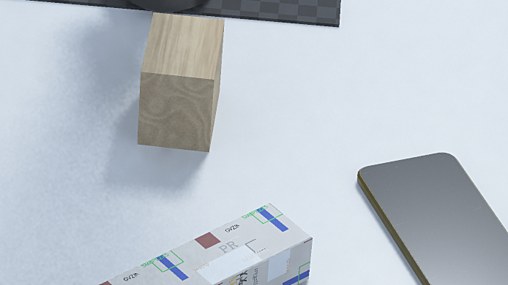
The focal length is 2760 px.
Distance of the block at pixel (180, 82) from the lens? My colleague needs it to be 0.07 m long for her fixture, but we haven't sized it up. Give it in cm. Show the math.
Physical span ≈ 9.5 cm
Edge pixels: (173, 147), (187, 16)
Apparent span = √((187 - 173)² + (147 - 16)²) = 132 px
Distance = focal length × physical span / apparent span = 2760 × 9.5 / 132 = 198.6 cm
